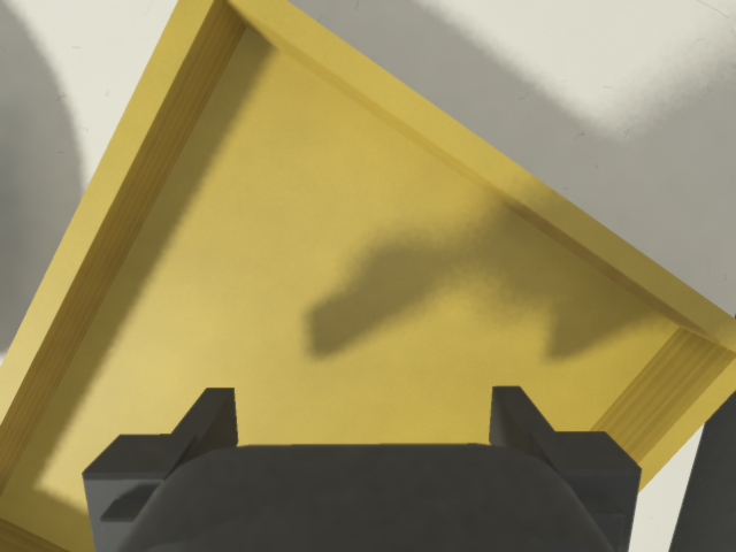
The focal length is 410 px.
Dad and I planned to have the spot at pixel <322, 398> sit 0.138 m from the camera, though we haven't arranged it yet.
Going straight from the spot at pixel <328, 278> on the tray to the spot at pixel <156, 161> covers 0.067 m.
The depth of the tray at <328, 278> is 0.148 m.
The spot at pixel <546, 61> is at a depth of 0.134 m.
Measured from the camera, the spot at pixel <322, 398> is 0.158 m away.
